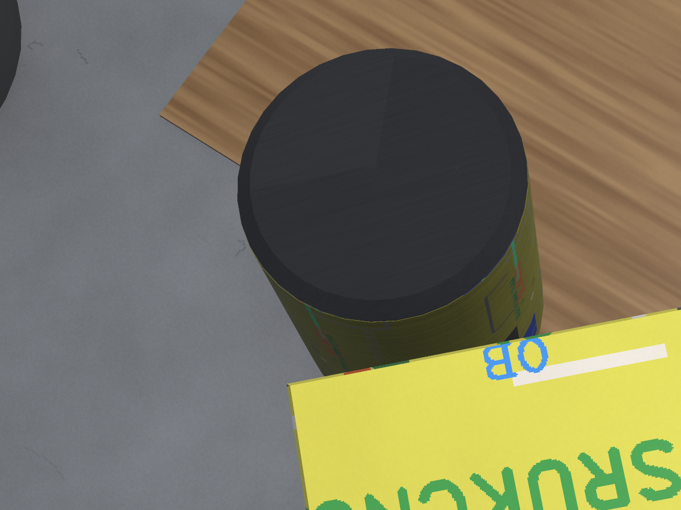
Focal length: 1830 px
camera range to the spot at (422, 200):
454 mm.
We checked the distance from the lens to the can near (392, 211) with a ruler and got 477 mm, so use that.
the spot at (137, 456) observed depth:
588 mm.
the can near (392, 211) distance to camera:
477 mm.
